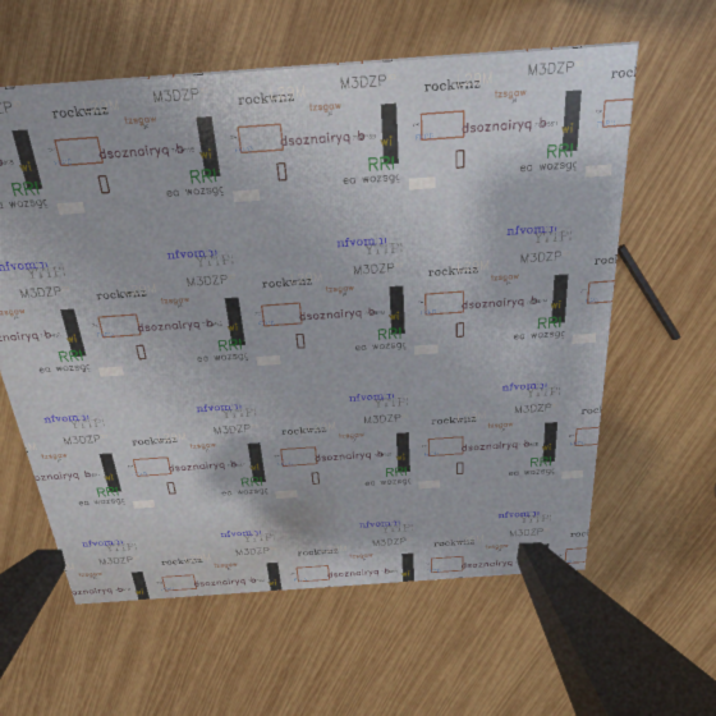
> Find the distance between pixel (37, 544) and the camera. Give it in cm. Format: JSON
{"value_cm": 26.6}
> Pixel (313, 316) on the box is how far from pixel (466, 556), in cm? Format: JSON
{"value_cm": 11.6}
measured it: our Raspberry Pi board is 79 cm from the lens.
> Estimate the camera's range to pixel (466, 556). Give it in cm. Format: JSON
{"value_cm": 21.1}
